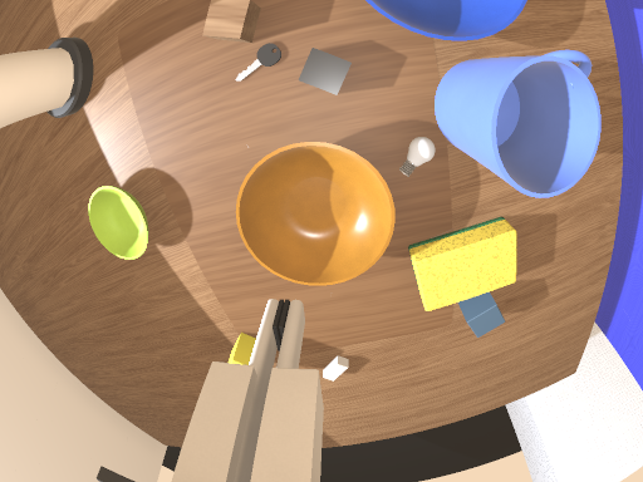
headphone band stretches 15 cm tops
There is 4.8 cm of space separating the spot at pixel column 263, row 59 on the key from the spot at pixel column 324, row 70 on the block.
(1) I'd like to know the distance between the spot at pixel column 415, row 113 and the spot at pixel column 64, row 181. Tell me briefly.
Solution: Straight line: 35.1 cm.
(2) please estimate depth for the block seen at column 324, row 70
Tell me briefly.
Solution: The camera is 16.6 cm from the block seen at column 324, row 70.
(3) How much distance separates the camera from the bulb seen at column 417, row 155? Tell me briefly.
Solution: It's 19.1 cm away.
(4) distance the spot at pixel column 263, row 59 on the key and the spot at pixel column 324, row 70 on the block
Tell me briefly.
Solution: I'll go with the given 4.8 cm.
